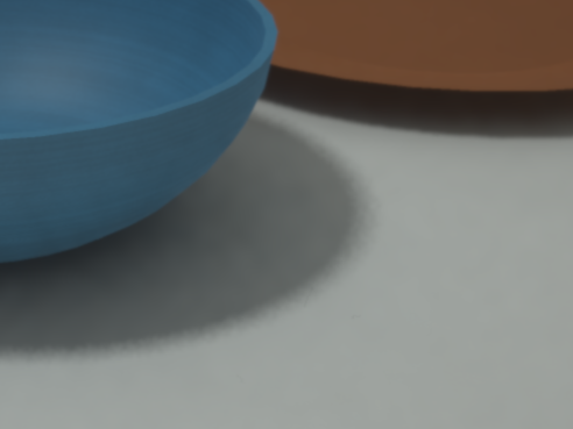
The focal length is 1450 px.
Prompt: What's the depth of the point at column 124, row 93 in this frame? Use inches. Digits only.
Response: 16.7

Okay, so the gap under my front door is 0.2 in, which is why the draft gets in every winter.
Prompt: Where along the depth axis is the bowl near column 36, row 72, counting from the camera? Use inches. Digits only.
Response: 17

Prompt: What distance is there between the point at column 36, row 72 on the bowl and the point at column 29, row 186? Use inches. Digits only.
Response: 5.1

